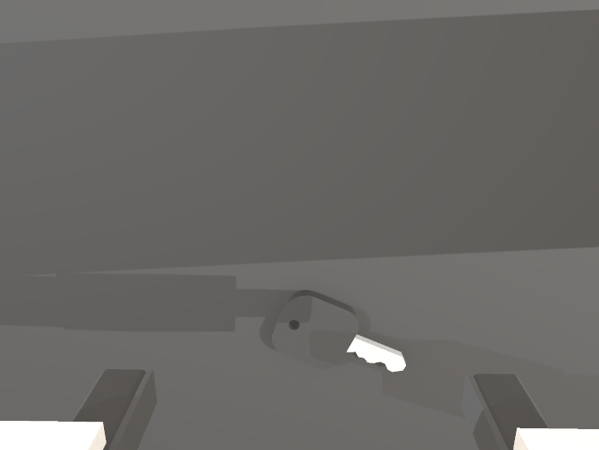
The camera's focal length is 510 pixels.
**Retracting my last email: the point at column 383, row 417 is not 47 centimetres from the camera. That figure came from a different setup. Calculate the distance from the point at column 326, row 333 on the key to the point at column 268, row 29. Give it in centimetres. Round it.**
10

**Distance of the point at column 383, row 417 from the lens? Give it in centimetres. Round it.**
19

